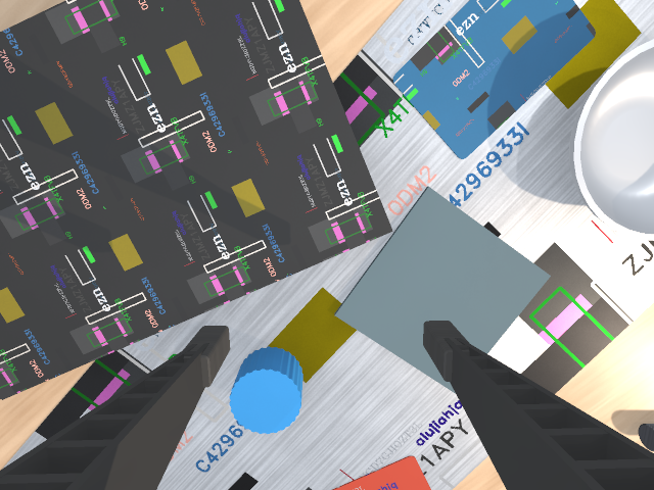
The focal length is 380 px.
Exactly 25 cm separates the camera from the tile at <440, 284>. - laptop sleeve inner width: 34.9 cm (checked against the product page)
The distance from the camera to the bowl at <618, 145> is 23.5 cm.
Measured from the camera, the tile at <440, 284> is 25 cm away.
